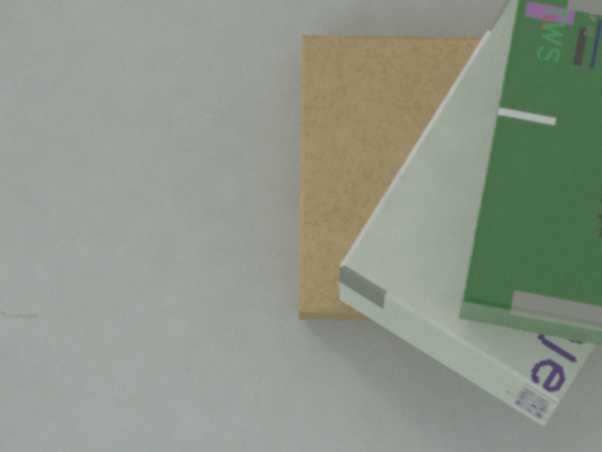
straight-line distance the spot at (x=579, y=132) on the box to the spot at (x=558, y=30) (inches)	0.7
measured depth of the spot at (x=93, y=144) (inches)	41.1
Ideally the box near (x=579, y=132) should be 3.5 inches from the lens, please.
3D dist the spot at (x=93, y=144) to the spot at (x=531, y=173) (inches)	6.2
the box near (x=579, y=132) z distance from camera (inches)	35.8
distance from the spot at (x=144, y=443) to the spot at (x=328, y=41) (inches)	3.5
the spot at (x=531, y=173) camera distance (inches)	35.8
